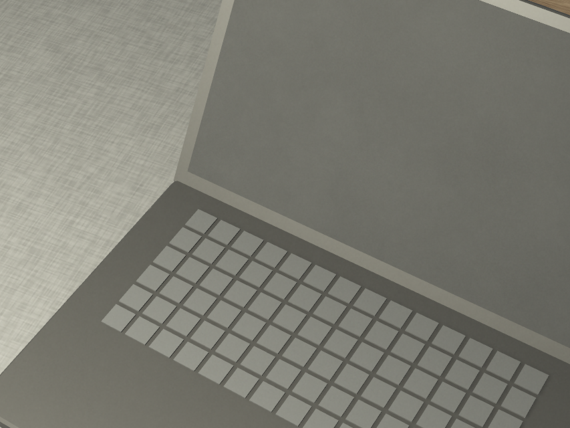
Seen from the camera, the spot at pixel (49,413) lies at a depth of 74.4 centimeters.
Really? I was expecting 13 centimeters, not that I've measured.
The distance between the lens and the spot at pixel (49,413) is 74.4 centimeters.
